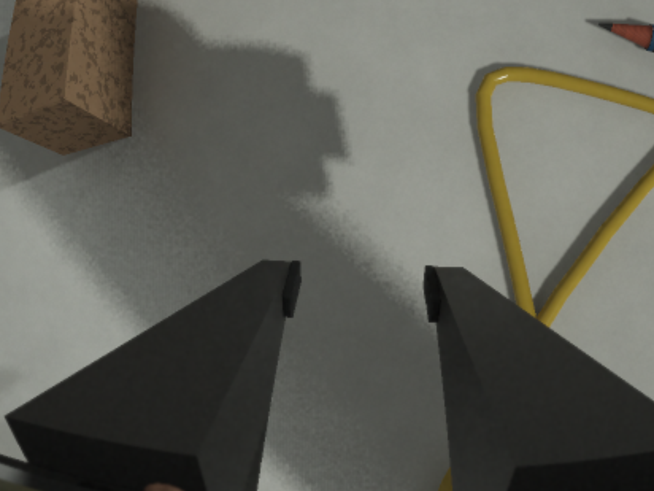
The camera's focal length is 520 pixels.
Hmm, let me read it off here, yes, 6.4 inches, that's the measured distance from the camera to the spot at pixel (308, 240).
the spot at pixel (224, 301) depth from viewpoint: 3 inches
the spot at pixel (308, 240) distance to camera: 6.4 inches
